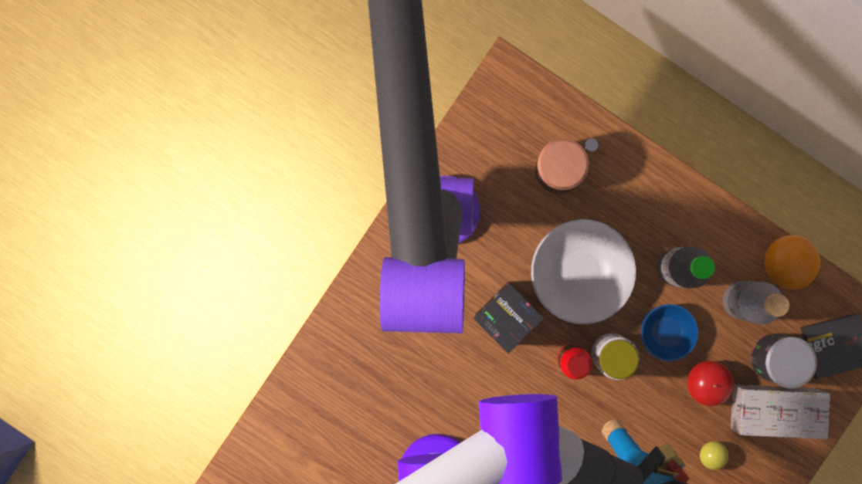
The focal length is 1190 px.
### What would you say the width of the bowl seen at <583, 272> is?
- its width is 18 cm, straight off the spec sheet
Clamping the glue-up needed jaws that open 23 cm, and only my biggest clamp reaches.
18 cm

